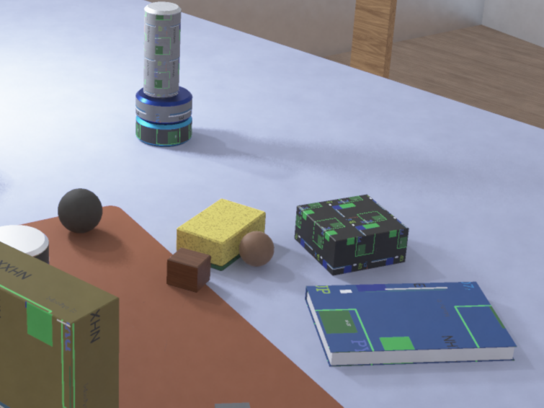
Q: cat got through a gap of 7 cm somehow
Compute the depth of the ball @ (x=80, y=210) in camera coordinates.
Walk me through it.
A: Physical span ~ 5.5 cm
Opposite edges: (58, 210), (101, 210)
Span in the image = 101 - 58 = 43 px
Focal length ~ 1200 px
Depth = focal length * physical span / span in the image = 1200 * 5.5 / 43 = 153.5 cm
